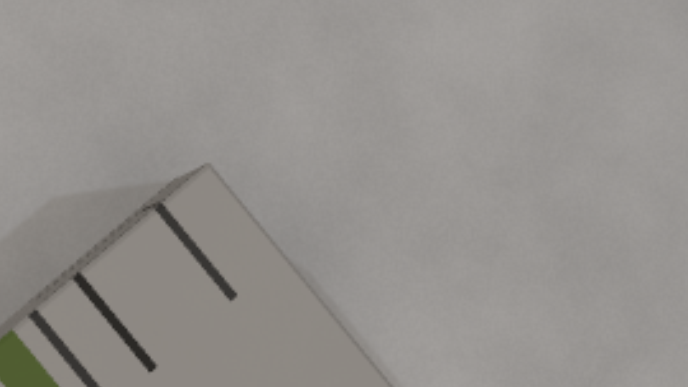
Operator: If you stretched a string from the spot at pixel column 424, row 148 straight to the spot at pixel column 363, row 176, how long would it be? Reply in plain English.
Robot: 1.5 centimetres or so.
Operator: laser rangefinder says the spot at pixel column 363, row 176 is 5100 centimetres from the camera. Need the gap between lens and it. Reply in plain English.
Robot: 5100 centimetres can't be right. It looks like about 26.5 centimetres.
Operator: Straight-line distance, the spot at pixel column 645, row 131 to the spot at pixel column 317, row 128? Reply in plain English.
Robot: About 7.4 centimetres, straight-line.
